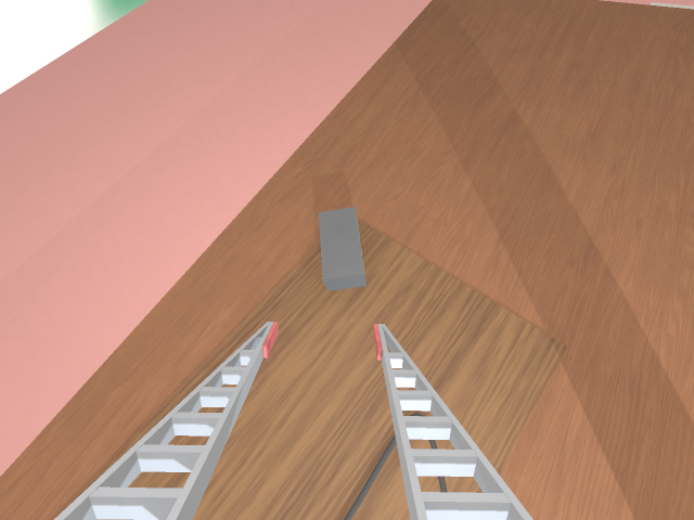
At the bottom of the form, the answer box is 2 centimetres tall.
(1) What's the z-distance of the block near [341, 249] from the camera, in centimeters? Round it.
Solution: 34 centimetres
